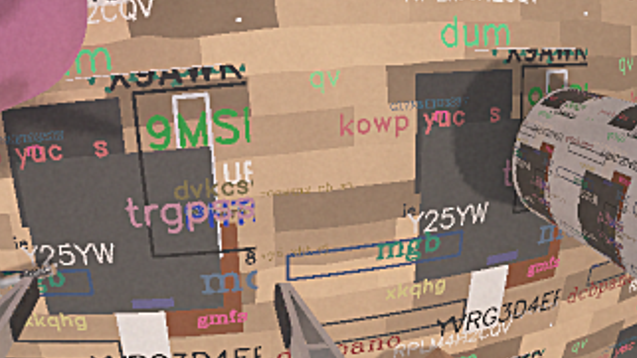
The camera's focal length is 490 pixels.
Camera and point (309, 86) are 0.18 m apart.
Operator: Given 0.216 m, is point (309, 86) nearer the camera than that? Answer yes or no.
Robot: Yes
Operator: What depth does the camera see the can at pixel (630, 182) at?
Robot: 0.141 m
